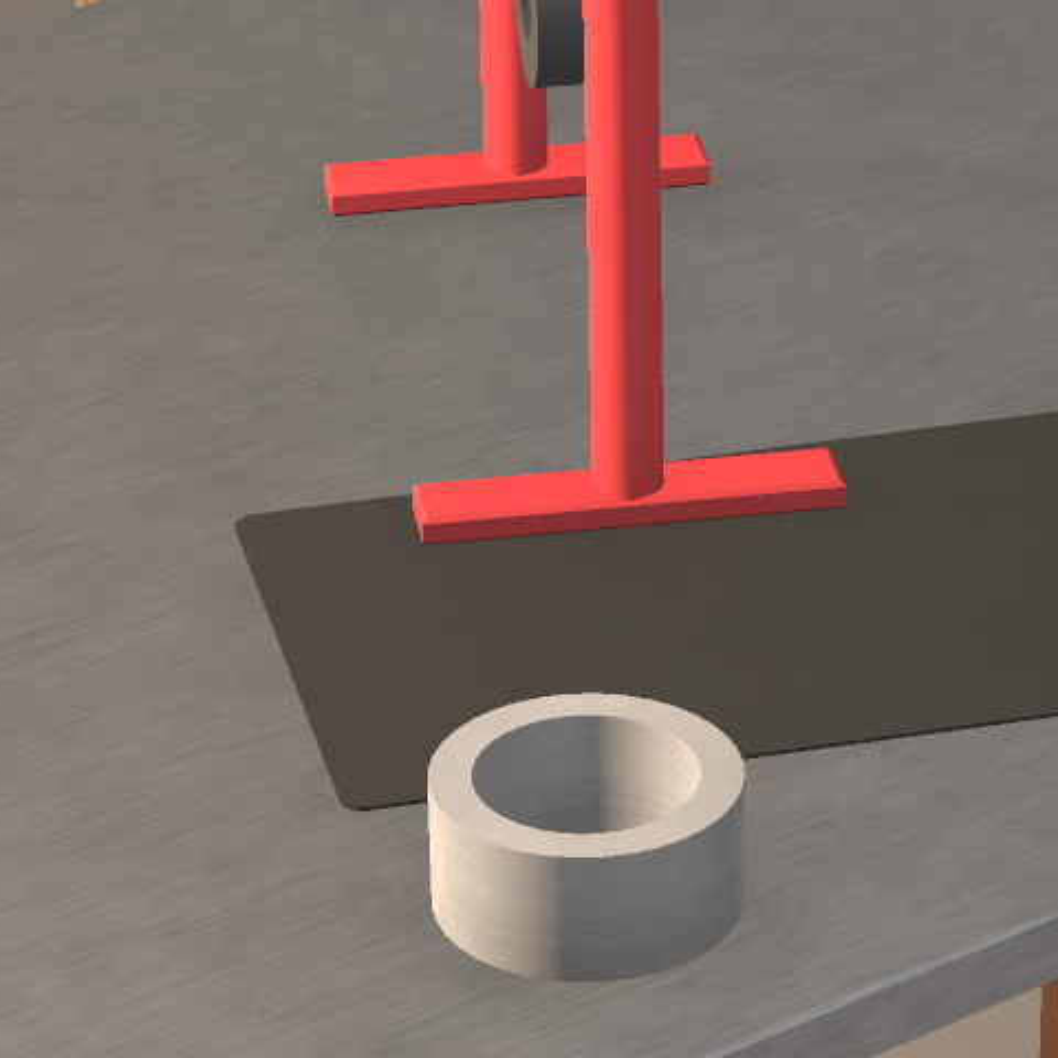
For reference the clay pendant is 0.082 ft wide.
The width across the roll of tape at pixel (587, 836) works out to 0.3 ft.
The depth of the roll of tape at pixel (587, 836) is 6 ft.
